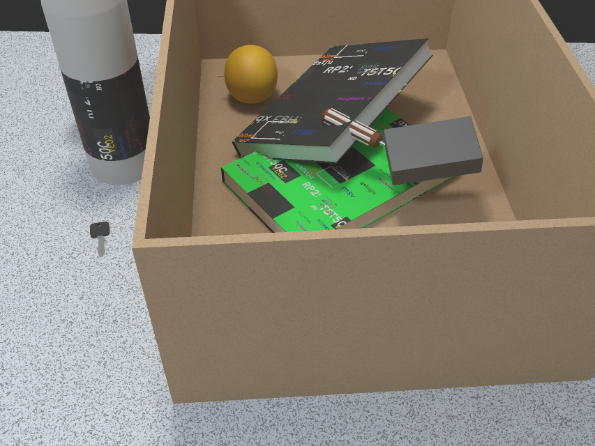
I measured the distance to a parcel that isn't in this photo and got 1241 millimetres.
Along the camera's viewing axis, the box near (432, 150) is 745 millimetres out.
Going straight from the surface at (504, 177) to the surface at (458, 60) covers 249 millimetres.
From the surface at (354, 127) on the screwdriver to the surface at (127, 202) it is 292 millimetres.
